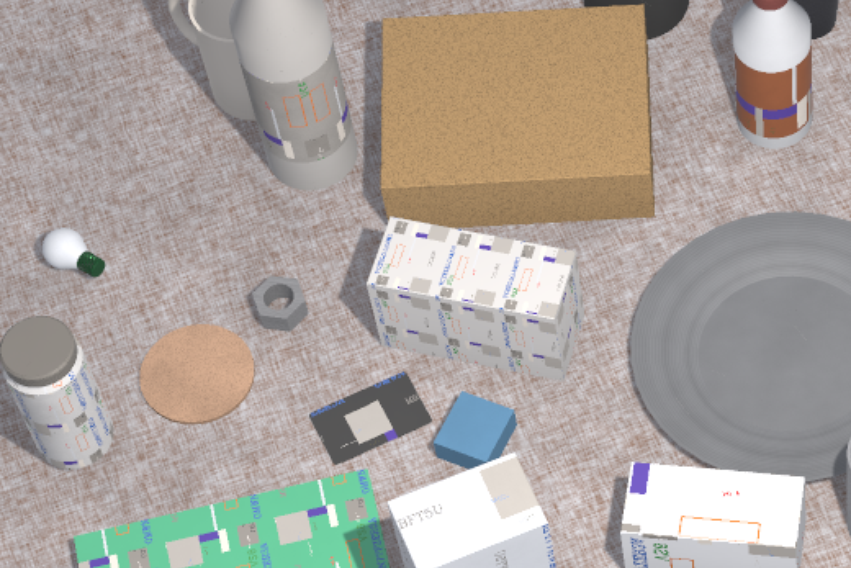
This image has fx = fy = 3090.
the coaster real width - 0.09 m
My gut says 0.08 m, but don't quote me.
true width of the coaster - 0.09 m
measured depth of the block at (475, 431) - 2.44 m
